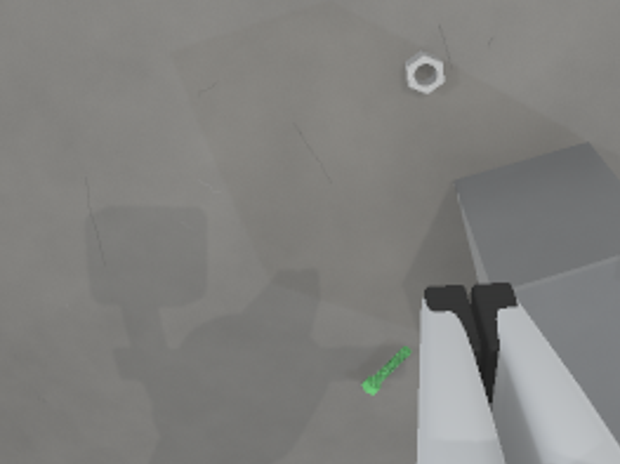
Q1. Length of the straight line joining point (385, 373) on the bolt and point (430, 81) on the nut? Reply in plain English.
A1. Around 14 cm, point to point.

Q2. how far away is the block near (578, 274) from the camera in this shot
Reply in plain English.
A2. Estimated at 19 cm.

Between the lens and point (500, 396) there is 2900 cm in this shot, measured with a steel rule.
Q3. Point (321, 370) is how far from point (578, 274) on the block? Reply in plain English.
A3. The distance is about 16 cm.

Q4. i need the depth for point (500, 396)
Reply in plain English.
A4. 2900 cm can't be right. It looks like about 10 cm.

